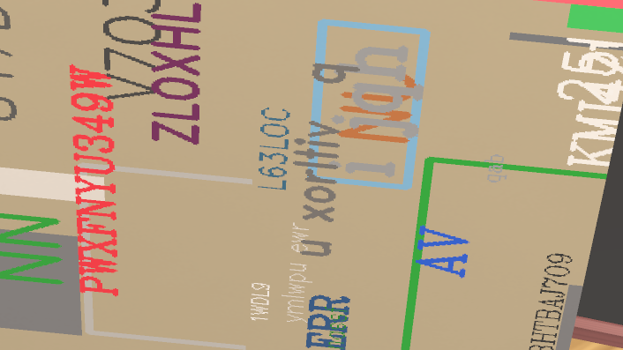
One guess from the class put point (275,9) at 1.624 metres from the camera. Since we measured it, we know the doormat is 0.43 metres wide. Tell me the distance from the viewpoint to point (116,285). Approx. 0.502 metres.
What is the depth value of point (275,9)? Approx. 0.434 metres.
